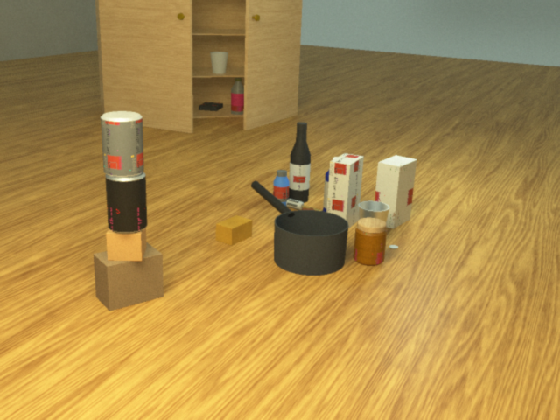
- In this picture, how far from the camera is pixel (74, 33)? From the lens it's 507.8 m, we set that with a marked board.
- 507.8 m can't be right. It looks like about 507.8 cm.
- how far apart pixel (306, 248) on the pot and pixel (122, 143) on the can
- 46.8 cm
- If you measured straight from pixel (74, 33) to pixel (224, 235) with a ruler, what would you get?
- 403.5 cm
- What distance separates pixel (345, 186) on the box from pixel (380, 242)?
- 23.4 cm
